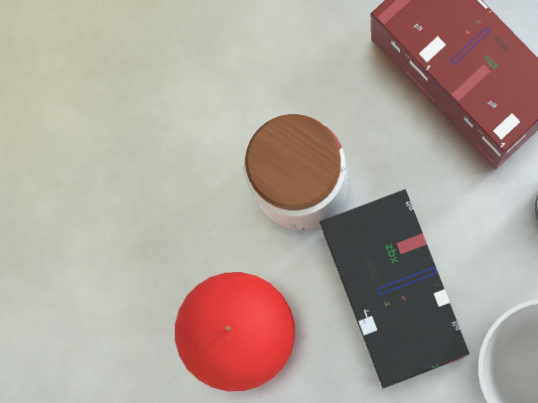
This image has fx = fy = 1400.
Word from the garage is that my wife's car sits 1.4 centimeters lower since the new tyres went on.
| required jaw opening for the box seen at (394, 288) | 6.1 centimeters |
